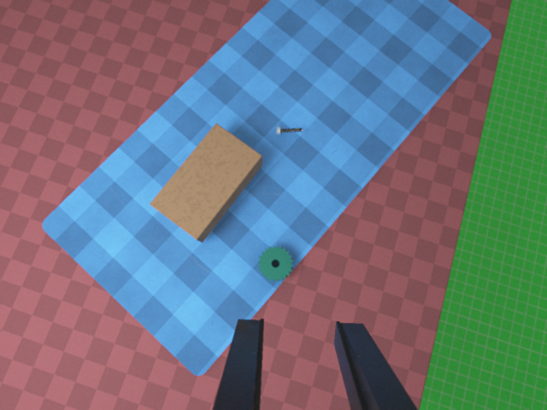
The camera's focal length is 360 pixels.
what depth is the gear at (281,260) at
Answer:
Estimated at 37.3cm.
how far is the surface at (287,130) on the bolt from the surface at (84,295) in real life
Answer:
I get 28.2cm.
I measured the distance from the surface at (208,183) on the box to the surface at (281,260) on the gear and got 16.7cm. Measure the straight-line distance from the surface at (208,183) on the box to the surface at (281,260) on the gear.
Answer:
You said it's 16.7cm.
